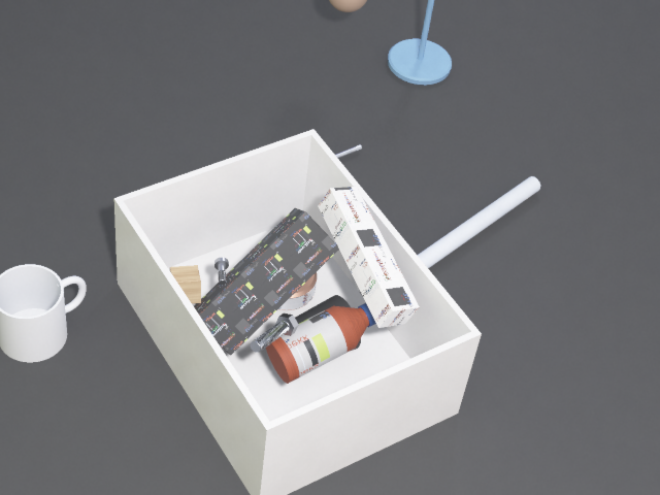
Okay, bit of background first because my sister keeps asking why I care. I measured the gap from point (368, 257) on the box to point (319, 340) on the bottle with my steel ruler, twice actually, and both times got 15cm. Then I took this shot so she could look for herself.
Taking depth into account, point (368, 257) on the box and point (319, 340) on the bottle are 15cm apart.
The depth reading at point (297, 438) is 188cm.
